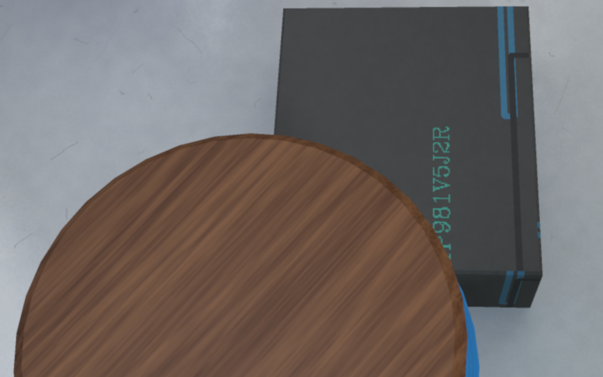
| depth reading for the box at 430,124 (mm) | 265 |
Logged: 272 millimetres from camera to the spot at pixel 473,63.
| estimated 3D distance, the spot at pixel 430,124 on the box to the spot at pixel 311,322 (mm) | 128 |
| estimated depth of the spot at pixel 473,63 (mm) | 272 |
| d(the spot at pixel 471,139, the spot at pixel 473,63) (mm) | 24 |
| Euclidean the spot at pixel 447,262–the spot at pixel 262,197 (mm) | 32 |
